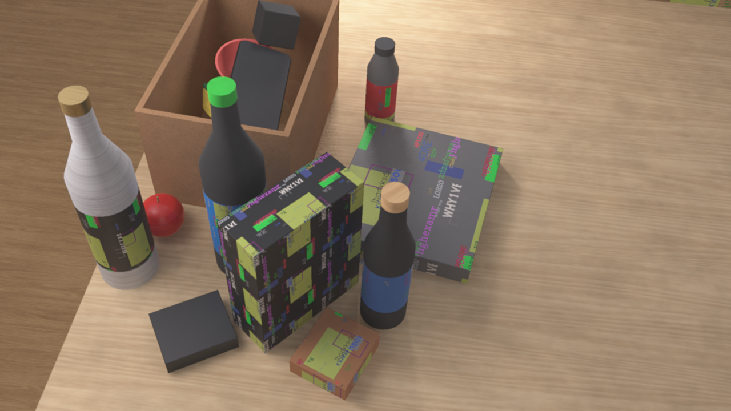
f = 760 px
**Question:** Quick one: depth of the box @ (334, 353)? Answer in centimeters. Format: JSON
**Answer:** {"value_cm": 90.9}

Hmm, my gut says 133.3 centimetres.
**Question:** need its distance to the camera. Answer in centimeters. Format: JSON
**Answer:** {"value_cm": 90.9}

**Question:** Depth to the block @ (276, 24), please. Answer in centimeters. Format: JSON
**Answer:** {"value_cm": 108}

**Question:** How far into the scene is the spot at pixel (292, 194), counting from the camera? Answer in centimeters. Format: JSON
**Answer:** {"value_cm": 83.8}

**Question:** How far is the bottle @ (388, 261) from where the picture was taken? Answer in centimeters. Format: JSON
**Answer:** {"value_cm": 85.6}

